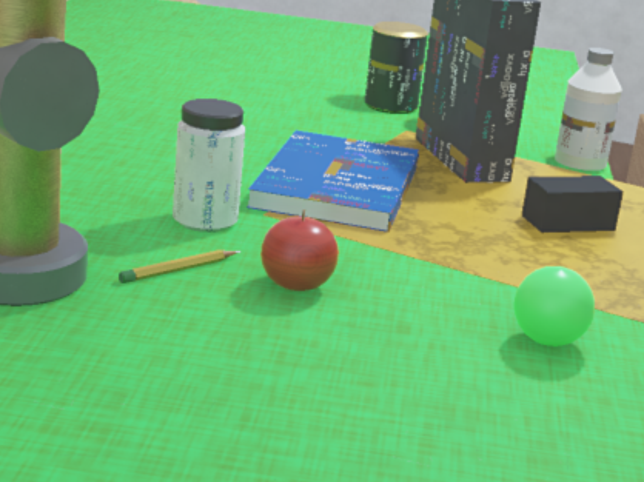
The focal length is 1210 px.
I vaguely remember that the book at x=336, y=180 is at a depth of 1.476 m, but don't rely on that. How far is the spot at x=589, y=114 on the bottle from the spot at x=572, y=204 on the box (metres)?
They're about 0.228 m apart.
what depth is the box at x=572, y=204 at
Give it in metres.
Roughly 1.248 m.
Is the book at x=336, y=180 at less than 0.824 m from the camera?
No
